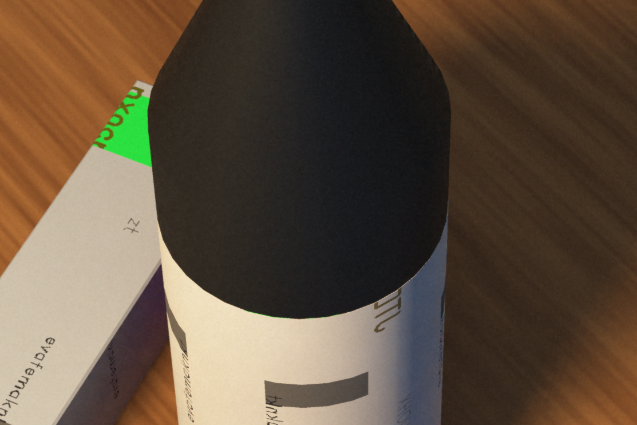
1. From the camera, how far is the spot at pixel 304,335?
67.3 cm
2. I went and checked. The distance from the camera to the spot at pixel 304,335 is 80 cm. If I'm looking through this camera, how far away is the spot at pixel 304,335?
80 cm
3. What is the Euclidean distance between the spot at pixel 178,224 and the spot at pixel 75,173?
21.5 cm
